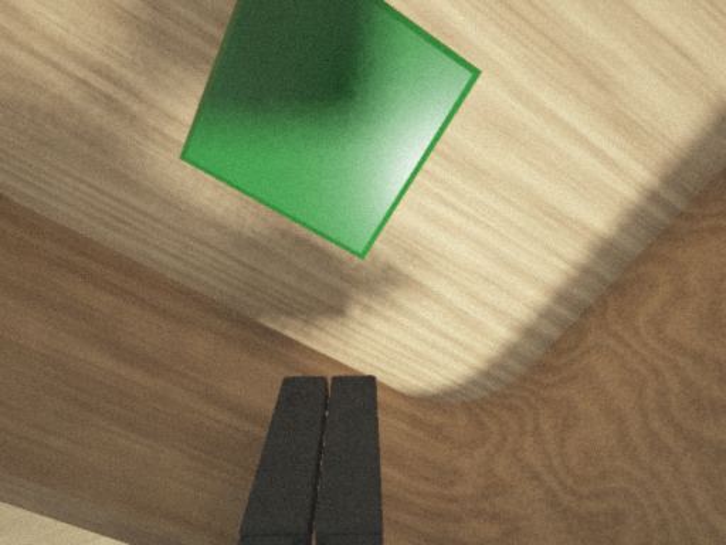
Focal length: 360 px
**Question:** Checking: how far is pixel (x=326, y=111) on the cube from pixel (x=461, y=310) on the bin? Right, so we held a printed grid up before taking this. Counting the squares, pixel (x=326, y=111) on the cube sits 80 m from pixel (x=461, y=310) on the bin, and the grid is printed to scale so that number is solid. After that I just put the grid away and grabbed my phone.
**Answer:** That 80 m doesn't fit this picture. I'd estimate 80 mm.

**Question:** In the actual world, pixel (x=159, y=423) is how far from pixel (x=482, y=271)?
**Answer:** 94 mm.

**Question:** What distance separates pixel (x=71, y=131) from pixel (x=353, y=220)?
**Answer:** 87 mm.

